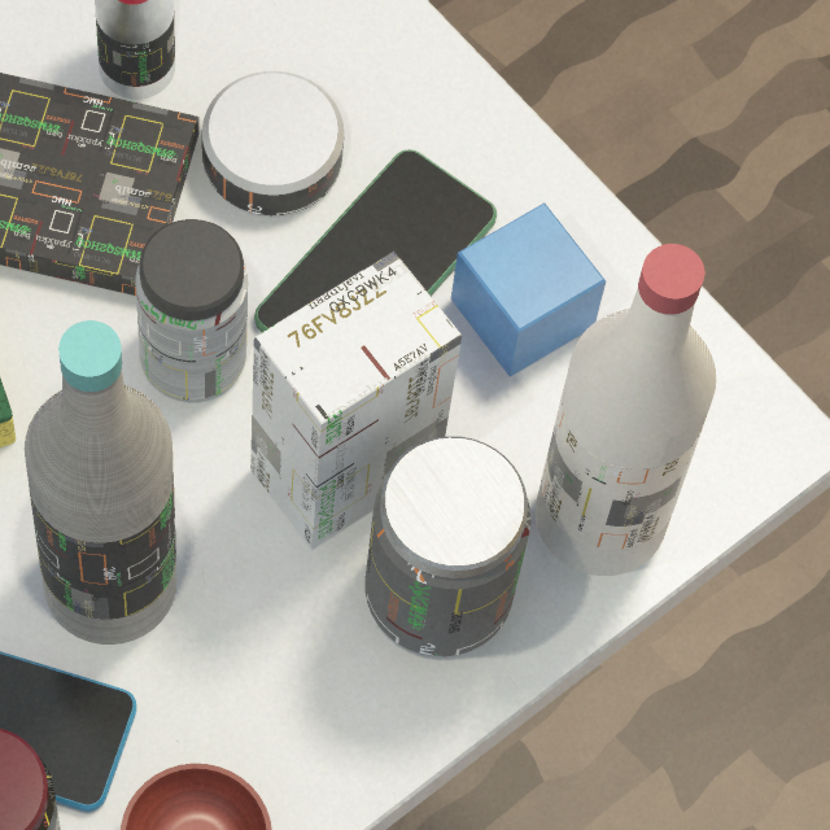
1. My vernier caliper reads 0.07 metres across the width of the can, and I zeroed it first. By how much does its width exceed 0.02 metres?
0.05 metres
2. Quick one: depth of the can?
about 1.51 metres
